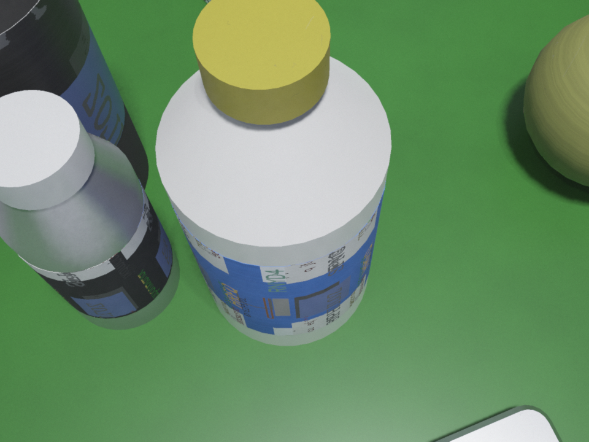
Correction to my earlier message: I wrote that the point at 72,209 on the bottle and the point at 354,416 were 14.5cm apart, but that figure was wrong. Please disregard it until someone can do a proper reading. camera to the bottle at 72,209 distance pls It's 18.9cm away.
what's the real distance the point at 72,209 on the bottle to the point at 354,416 Approximately 12.6cm.
